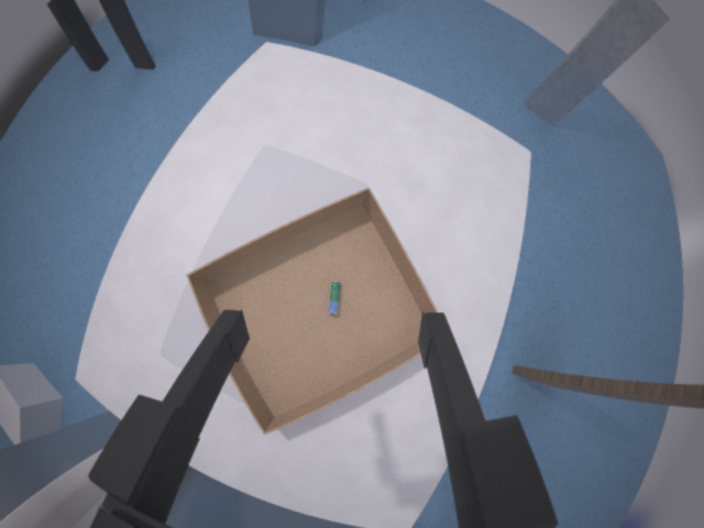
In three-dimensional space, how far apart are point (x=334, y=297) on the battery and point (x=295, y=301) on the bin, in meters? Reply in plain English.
Somewhere around 0.063 meters.
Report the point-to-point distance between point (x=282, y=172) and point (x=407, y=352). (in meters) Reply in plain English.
approx 0.372 meters
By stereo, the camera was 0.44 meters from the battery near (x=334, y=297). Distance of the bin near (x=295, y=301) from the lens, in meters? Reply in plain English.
0.445 meters.
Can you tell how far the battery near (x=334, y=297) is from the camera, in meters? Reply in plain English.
0.44 meters, as you mentioned.
